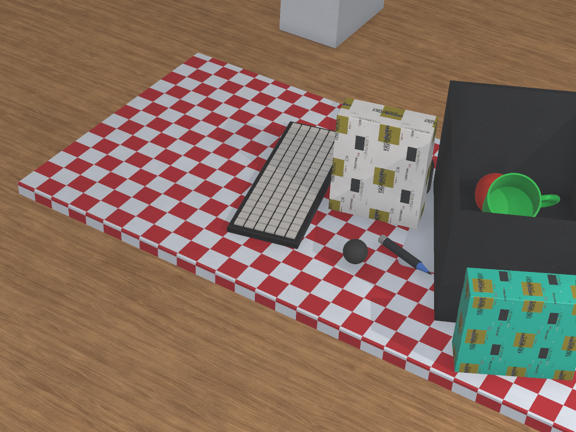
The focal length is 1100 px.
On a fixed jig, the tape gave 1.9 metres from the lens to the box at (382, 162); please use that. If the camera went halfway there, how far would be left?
0.95 metres
